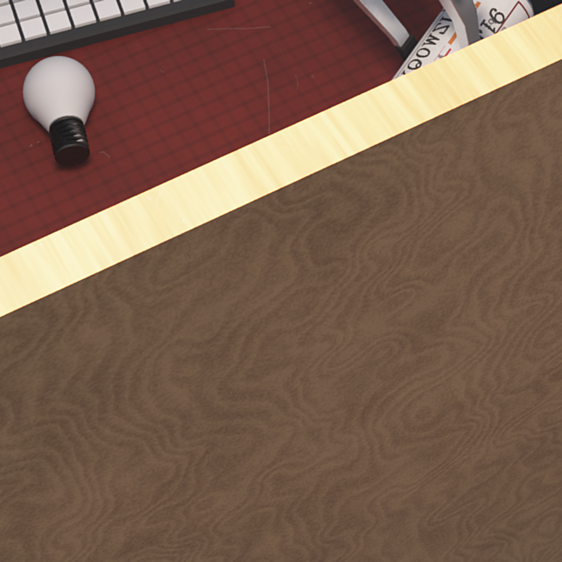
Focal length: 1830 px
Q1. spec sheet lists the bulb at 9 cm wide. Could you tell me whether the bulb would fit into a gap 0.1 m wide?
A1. yep

